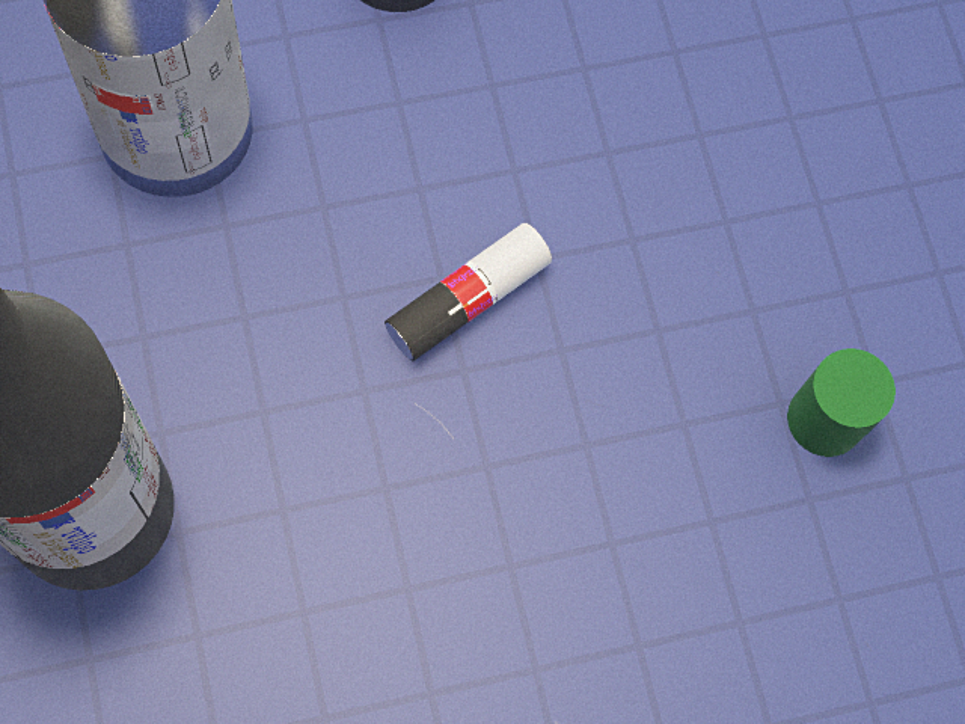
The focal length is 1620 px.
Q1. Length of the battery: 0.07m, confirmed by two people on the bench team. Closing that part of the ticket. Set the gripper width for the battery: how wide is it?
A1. The true width of the battery is 0.018m.

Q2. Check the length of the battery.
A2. The true length of the battery, not its pixel size, is 0.07m.

